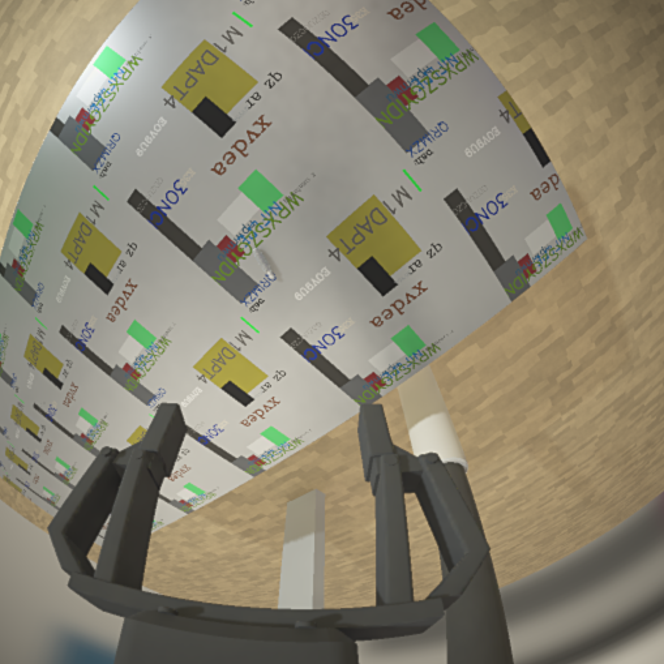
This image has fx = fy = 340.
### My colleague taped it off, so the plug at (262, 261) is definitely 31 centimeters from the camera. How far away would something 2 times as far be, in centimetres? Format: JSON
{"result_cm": 62}

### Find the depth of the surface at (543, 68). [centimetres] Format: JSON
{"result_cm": 62}

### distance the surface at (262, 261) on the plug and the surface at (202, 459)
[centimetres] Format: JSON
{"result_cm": 32.9}

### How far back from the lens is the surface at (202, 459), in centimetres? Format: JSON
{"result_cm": 46.4}

